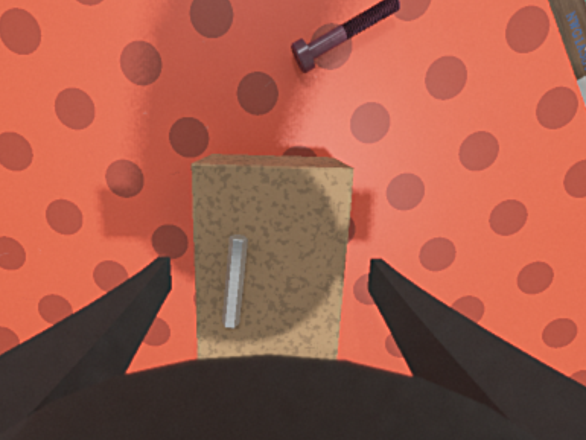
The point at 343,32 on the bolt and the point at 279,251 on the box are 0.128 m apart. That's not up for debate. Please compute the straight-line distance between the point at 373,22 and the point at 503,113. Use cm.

10.3 cm

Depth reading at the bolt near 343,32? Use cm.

18 cm

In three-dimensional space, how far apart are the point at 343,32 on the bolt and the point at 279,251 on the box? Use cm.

12.8 cm

